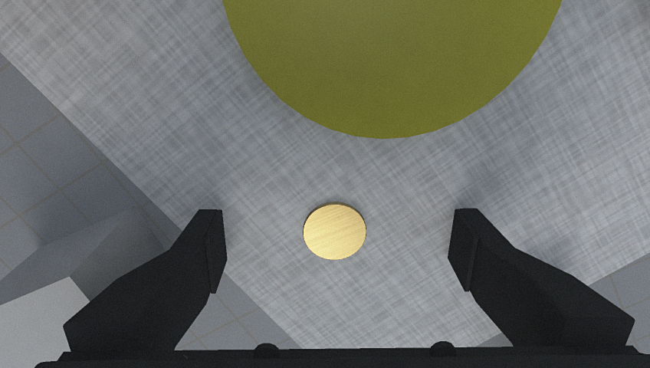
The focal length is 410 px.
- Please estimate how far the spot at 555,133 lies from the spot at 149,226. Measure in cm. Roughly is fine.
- They're about 13 cm apart.
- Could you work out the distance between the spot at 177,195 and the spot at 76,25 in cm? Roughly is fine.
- Estimated: 5 cm.
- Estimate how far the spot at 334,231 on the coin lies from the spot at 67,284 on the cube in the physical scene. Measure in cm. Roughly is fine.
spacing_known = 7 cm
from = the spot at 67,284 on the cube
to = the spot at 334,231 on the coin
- I get 7 cm.
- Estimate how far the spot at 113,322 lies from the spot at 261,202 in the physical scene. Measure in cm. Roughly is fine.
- I get 6 cm.
